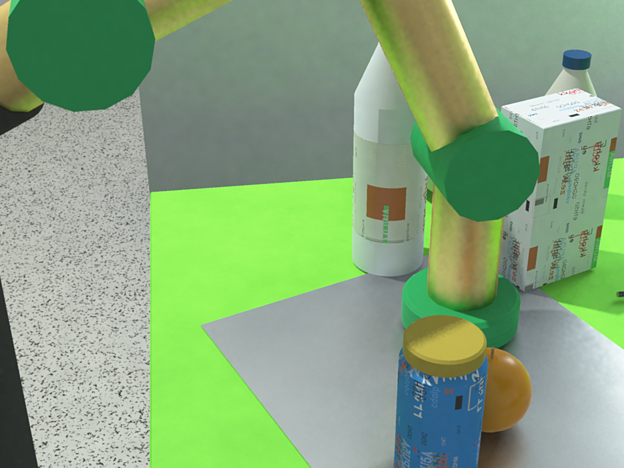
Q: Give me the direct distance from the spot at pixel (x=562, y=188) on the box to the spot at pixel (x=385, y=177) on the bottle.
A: 17.1 cm
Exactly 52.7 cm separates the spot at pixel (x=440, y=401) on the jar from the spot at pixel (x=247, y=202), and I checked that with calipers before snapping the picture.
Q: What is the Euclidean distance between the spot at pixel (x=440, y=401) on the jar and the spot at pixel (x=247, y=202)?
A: 52.7 cm
